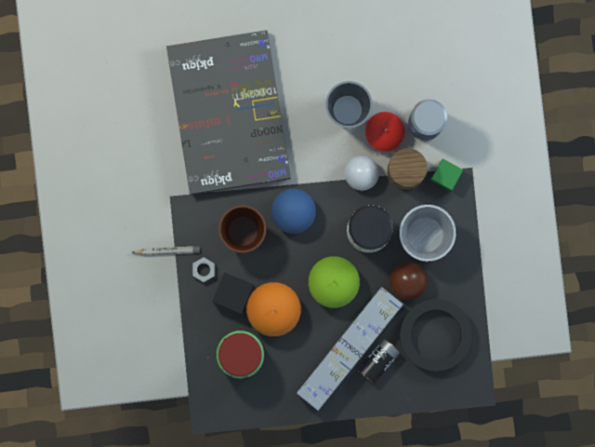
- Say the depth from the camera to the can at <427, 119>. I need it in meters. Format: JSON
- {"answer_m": 5.12}
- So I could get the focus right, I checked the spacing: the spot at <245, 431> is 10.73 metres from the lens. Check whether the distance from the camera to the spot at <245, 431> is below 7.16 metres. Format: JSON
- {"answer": false}
